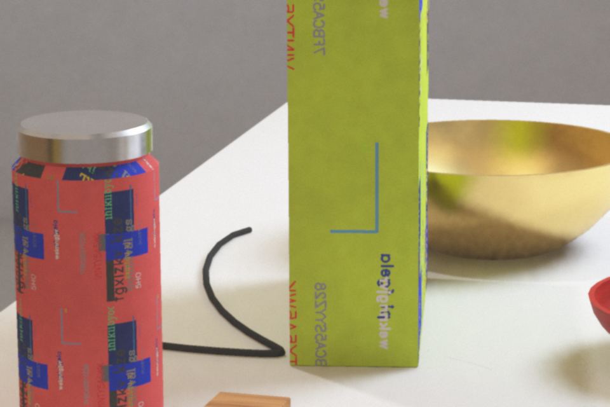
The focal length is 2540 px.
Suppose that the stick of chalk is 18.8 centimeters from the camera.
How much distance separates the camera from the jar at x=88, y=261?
113.7 centimeters
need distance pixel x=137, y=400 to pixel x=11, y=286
300 centimeters
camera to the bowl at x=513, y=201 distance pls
143.7 centimeters
